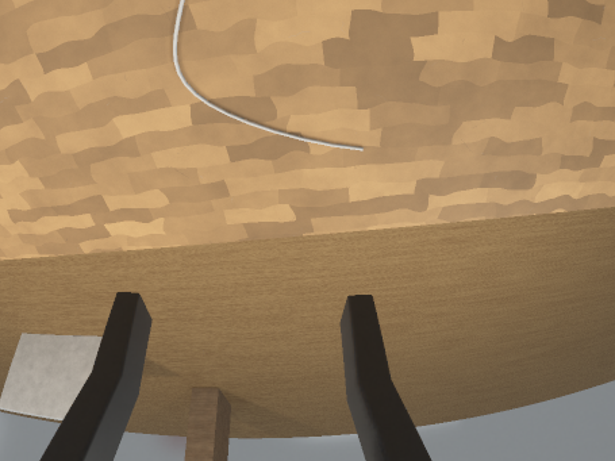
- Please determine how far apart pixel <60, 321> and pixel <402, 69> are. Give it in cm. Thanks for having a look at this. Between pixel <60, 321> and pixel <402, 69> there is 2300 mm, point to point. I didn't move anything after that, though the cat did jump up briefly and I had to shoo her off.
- 230 centimeters.
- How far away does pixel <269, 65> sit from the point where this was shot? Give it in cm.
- 32.5 centimeters.
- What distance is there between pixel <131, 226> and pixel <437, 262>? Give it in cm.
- 145.5 centimeters.
